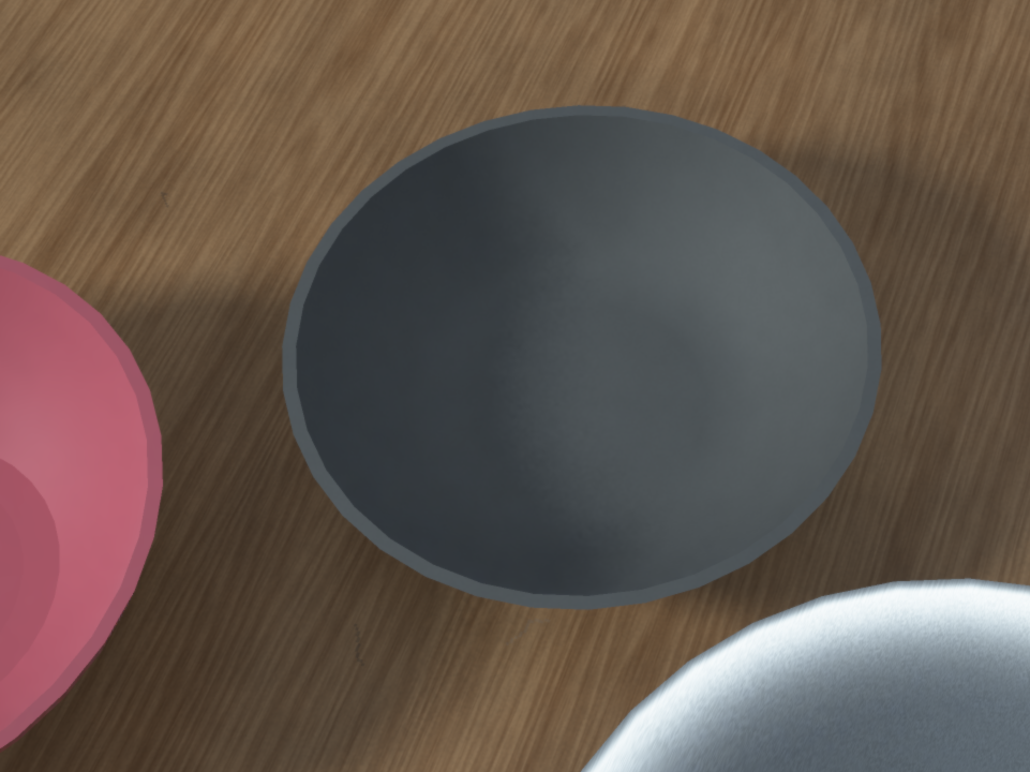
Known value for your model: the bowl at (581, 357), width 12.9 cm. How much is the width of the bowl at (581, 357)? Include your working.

Actual span = 12.9 cm (given)
Answer: 12.9 cm
